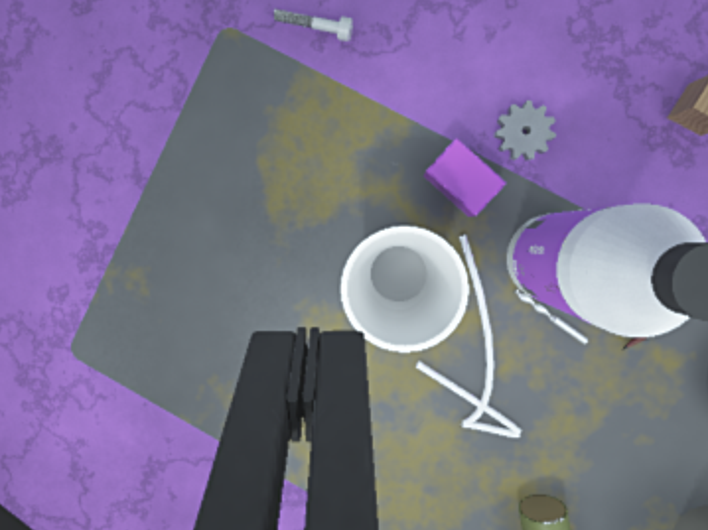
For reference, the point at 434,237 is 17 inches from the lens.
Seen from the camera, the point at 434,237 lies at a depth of 17 inches.
